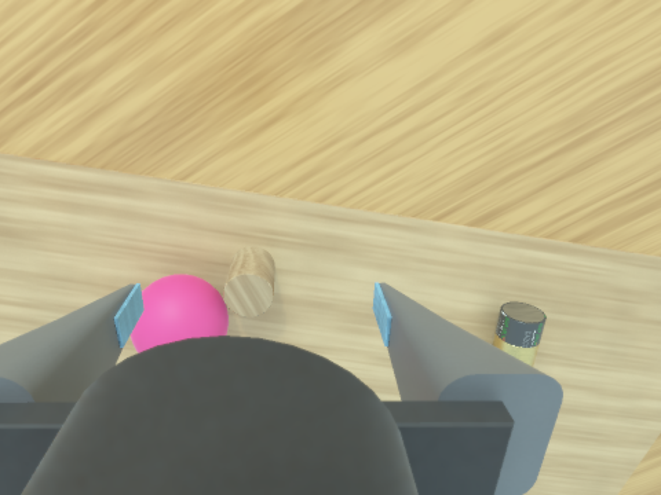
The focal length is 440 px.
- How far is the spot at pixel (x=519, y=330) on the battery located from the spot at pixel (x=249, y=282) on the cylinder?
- 16.8 cm
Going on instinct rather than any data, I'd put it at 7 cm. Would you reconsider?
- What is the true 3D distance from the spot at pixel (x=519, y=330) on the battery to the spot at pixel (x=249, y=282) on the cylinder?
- 16.8 cm
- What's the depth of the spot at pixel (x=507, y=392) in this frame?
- 8.2 cm
